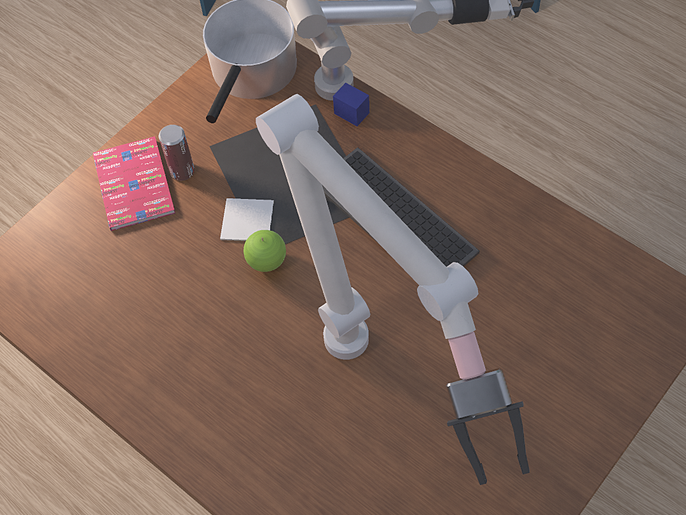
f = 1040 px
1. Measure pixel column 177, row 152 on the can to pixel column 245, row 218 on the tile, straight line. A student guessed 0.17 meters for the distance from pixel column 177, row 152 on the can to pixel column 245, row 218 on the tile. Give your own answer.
Roughly 0.19 meters in a straight line.
